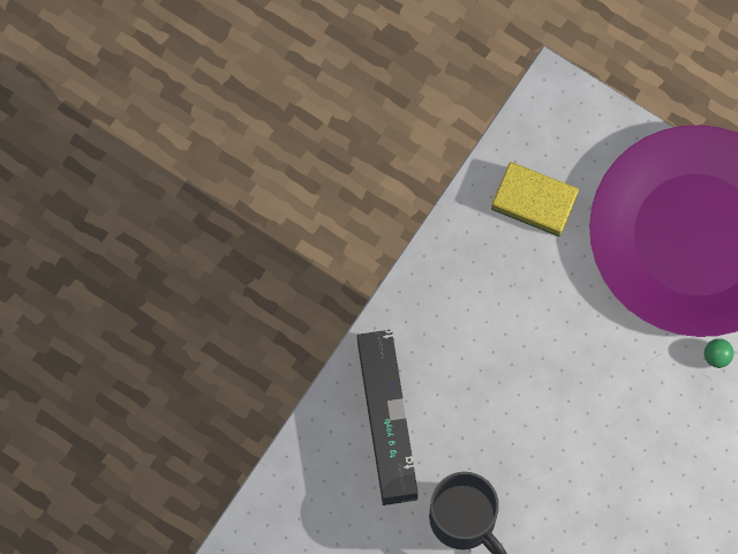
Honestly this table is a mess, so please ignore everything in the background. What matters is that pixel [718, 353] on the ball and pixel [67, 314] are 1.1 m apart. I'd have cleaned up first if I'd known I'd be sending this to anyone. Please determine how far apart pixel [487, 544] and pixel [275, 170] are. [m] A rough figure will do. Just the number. 1
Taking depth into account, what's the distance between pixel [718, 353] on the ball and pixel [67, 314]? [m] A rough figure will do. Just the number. 1.1
